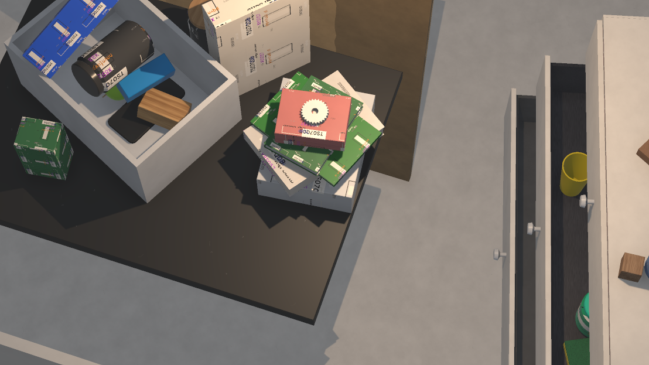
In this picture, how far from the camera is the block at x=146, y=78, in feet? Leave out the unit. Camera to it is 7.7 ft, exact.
7.7
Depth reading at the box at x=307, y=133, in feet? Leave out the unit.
7.3
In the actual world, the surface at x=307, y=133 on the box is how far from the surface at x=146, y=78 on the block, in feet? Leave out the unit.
1
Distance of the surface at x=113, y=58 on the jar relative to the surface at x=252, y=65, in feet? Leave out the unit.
0.8
